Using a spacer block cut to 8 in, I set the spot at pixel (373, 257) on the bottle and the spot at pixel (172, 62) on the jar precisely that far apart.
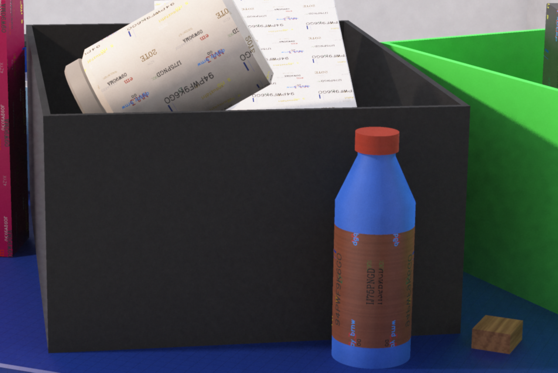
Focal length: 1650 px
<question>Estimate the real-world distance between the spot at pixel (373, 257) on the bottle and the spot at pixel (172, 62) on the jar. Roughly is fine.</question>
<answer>8 in</answer>
